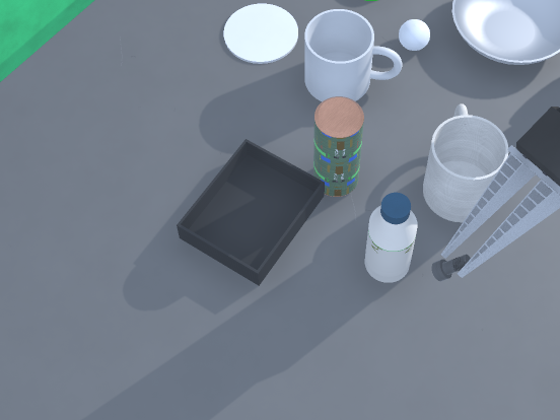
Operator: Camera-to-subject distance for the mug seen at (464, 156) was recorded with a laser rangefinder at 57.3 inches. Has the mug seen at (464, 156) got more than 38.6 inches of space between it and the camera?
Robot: yes
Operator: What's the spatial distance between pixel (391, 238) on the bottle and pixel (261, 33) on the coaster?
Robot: 18.6 inches
